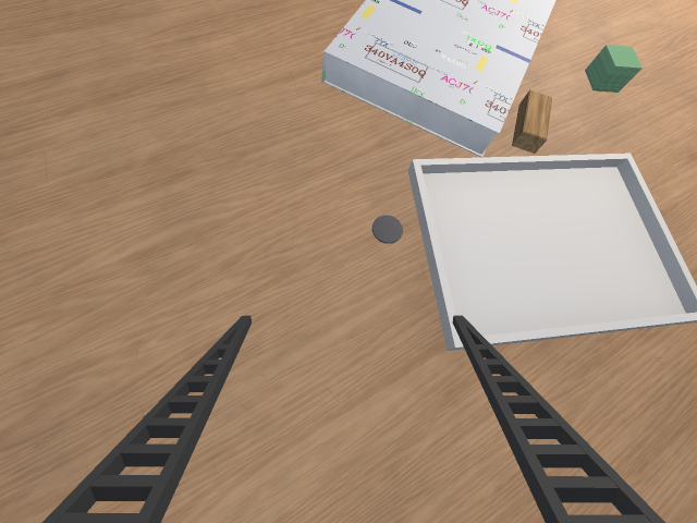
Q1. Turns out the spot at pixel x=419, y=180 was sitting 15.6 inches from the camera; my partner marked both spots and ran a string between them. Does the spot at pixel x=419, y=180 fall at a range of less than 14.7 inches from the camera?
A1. no

